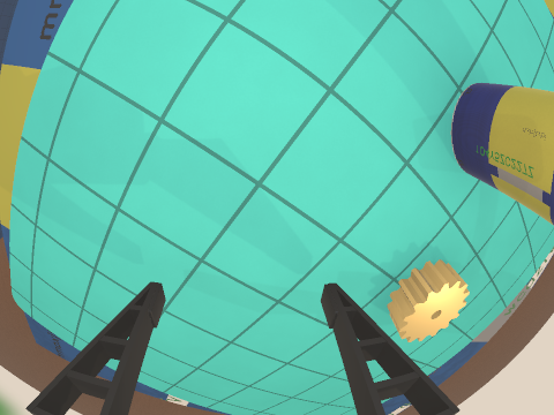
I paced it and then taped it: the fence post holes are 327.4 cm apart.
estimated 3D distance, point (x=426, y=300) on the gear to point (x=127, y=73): 19.8 cm.
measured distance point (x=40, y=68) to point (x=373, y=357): 22 cm.
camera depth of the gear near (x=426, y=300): 13 cm.
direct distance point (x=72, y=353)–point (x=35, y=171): 20.7 cm.
